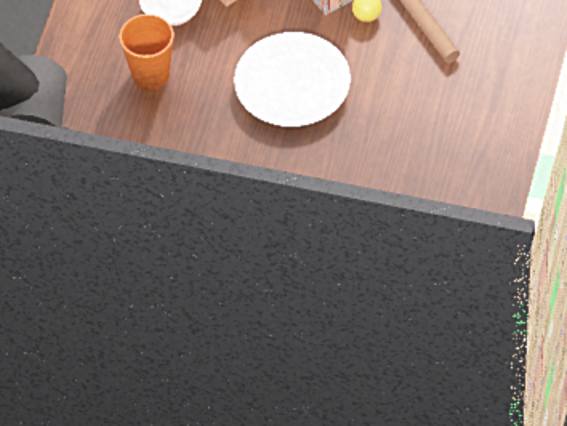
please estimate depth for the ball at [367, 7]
It's about 5 meters away.
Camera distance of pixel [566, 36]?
The depth is 5 meters.
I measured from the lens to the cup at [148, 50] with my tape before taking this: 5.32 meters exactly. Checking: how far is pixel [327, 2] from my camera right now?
Depth: 5.35 meters.
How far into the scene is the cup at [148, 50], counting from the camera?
That's 5.32 meters.
